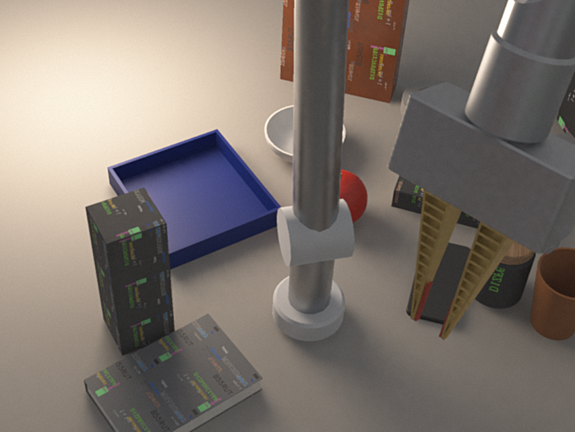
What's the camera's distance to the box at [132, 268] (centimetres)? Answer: 108.4 cm
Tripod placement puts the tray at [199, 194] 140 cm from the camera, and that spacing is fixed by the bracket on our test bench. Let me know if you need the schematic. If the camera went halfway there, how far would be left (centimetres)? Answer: 70 cm
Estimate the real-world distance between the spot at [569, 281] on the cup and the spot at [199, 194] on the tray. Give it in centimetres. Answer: 54.4 cm
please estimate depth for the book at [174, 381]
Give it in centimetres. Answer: 114.1 cm
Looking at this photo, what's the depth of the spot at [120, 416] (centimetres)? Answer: 110.3 cm
